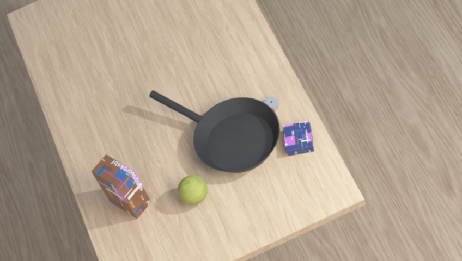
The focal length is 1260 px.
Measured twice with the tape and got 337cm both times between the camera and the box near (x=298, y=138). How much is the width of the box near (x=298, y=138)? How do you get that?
Distance ≈ 337.0 cm (given)
Edges: (285, 140), (312, 136)
Size in pixels = √((312 - 285)² + (140 - 136)²) = 27 px
Actual size = distance × size in pixels / focal length = 337.0 × 27 / 1260 = 7.2 cm
